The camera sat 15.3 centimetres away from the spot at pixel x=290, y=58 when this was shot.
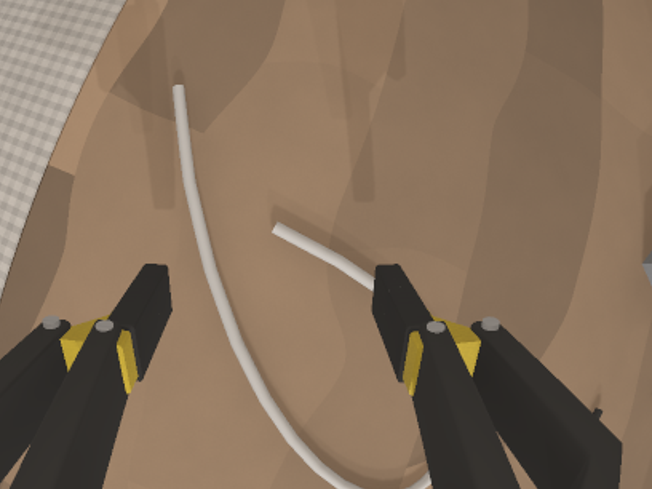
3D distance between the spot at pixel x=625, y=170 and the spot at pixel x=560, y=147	4.1 centimetres
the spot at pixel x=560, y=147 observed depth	16.7 centimetres
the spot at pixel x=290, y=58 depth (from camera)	15.3 centimetres
